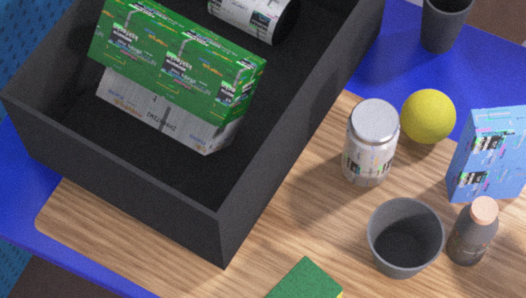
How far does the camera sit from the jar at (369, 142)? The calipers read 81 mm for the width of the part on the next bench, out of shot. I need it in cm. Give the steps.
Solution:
Actual size: about 6.1 cm
Opposite edges: (345, 136), (394, 148)
Size in pixels = sqrt((394 - 345)^2 + (148 - 136)^2) = 50 px
Focal length: about 1010 px
Distance from the camera = focal length * actual size / size in pixels = 1010 * 6.1 / 50 = 123.2 cm
